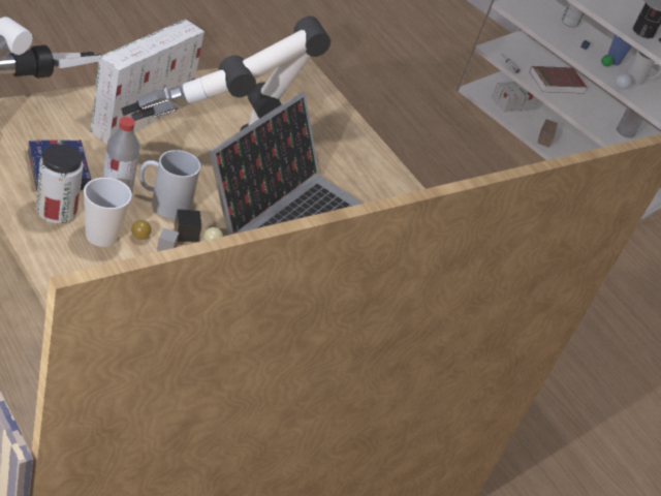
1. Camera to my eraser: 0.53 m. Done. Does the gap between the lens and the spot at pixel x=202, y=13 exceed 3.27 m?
yes
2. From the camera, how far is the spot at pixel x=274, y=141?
approximately 2.28 m
